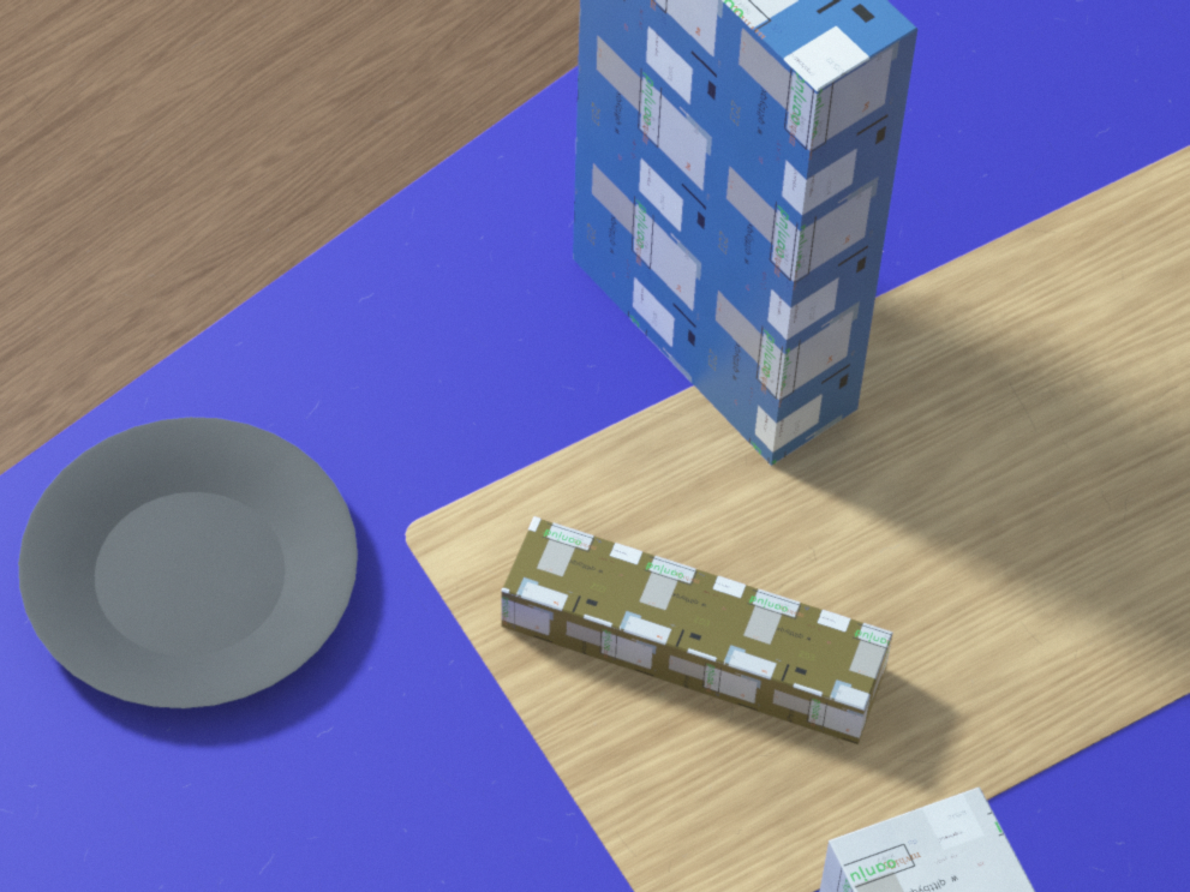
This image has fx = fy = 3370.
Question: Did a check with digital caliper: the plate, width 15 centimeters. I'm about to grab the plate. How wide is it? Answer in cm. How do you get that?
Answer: True size = 15.0 cm (as stated)
So the width is 15.0 cm.
